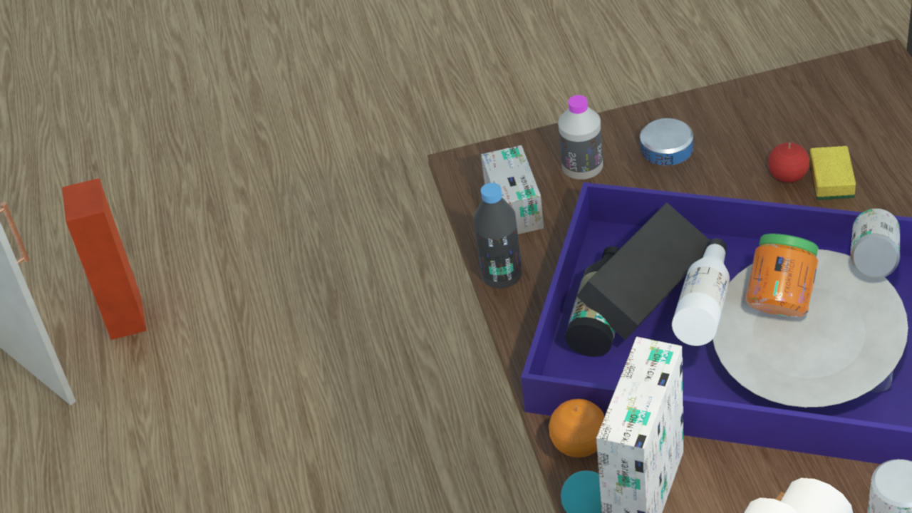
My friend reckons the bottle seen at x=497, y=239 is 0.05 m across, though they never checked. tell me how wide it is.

0.06 m

